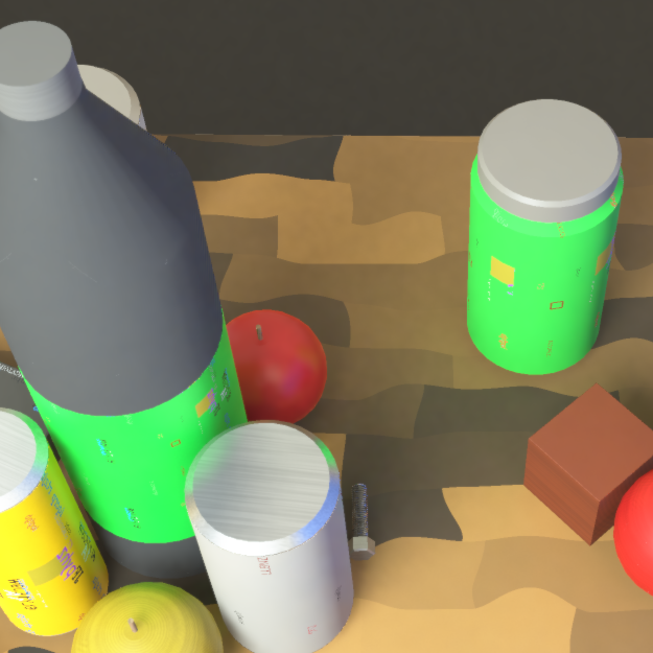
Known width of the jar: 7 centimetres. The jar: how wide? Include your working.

Actual size ≈ 7.0 cm (from the question)
There's nothing to calculate: the width is 7.0 cm.
